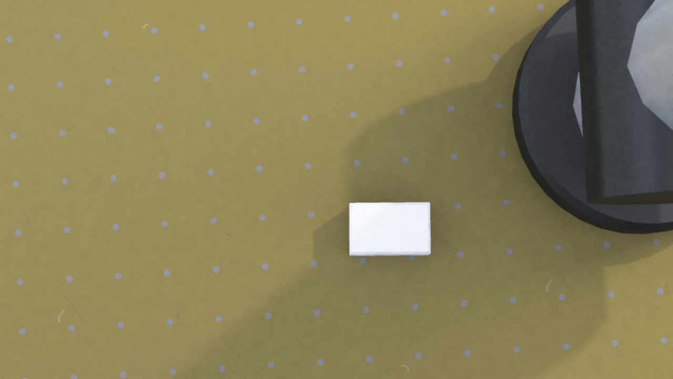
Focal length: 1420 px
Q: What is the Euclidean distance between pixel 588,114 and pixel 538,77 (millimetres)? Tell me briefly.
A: Around 101 millimetres.
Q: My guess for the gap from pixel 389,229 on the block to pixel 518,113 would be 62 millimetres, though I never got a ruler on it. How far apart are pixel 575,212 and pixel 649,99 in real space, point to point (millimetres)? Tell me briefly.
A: Roughly 160 millimetres.
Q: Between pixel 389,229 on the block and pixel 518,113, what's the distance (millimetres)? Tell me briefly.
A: approx 89 millimetres
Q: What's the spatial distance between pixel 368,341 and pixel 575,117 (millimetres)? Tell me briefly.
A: It comes to 159 millimetres.
